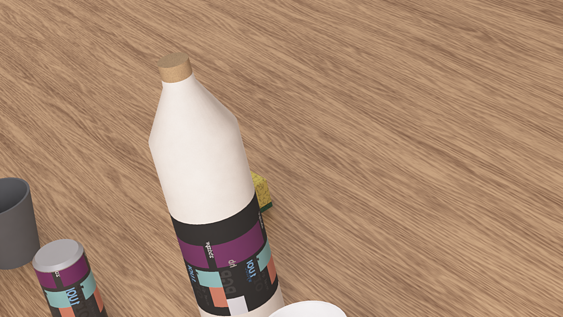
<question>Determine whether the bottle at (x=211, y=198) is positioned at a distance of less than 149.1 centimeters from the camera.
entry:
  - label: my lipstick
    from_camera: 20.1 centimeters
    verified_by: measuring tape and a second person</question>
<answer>Yes</answer>
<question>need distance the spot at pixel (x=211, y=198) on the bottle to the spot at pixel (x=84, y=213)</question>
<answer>42 centimeters</answer>
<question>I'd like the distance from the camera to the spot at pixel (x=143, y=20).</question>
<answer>200.1 centimeters</answer>
